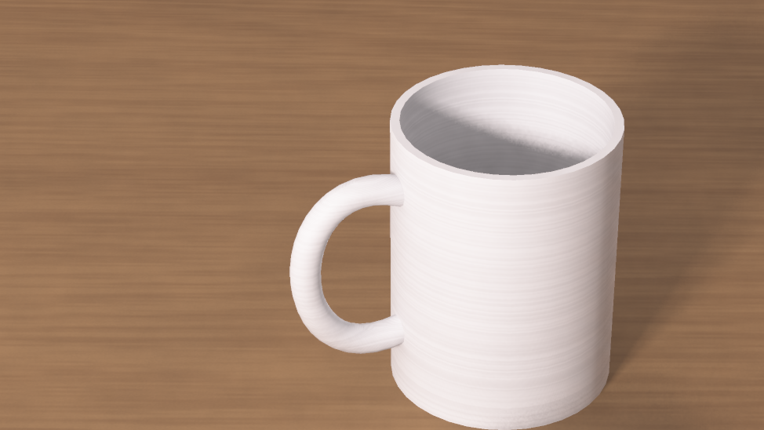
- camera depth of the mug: 660 mm
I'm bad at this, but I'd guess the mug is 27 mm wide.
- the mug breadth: 104 mm
